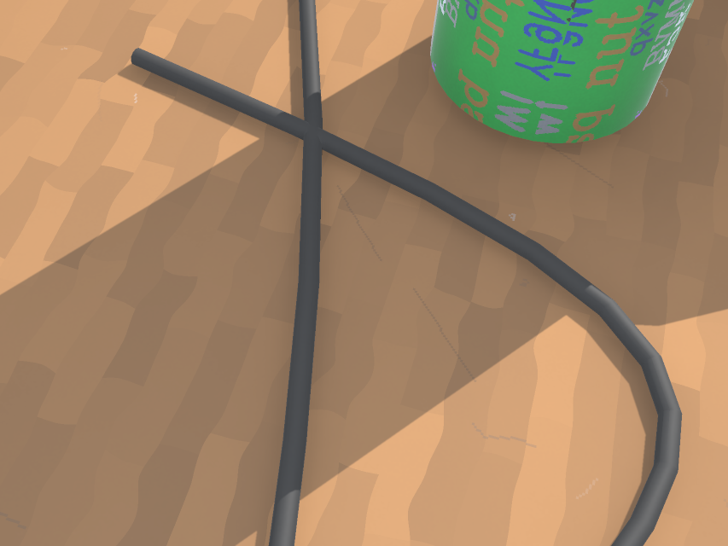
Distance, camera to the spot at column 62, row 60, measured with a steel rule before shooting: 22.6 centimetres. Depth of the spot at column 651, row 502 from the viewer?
16.3 centimetres
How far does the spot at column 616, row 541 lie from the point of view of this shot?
15.9 centimetres
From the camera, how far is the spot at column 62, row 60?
22.6 centimetres
